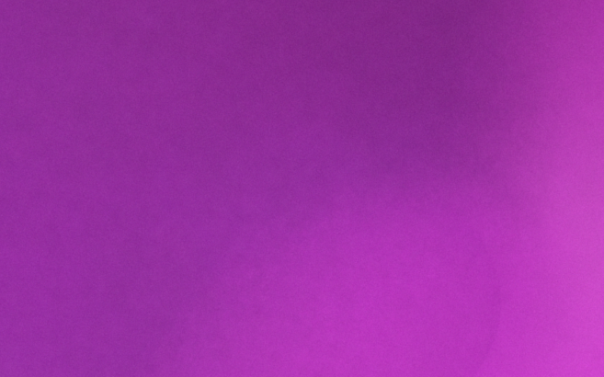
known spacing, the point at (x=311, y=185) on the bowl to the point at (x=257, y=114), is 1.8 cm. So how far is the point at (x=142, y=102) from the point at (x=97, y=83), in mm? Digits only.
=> 8
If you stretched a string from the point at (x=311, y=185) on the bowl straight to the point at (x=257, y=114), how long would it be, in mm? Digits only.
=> 18
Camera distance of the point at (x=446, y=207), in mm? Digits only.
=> 269
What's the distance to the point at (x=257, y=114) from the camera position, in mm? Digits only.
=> 282
